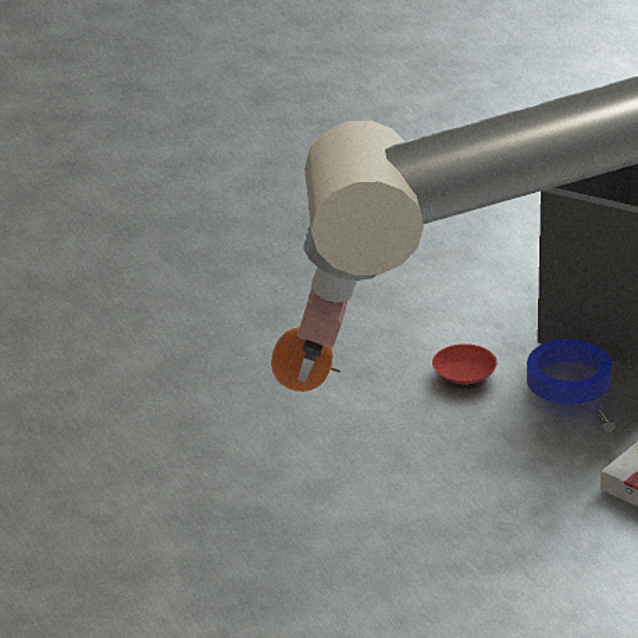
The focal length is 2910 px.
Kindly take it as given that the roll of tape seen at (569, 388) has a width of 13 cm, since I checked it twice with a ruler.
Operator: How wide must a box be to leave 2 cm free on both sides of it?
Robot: 17 cm
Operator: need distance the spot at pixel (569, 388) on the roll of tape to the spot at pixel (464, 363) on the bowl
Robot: ~19 cm
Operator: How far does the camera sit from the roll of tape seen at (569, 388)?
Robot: ~450 cm
